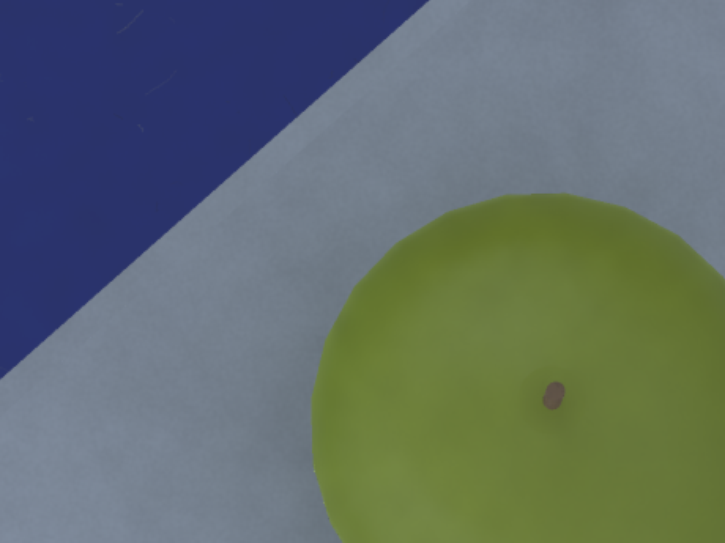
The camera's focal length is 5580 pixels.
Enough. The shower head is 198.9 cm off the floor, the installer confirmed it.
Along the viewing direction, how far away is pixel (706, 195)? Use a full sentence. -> Pixel (706, 195) has a depth from the camera of 80.1 cm.
